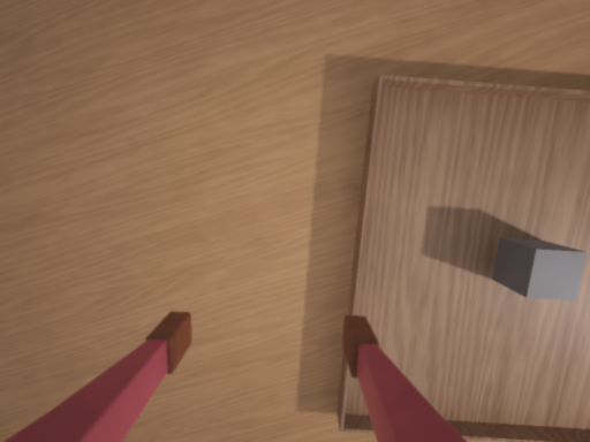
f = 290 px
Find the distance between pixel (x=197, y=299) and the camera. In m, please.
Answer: about 0.242 m
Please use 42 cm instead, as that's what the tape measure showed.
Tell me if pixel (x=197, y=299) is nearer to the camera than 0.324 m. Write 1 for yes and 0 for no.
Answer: 0
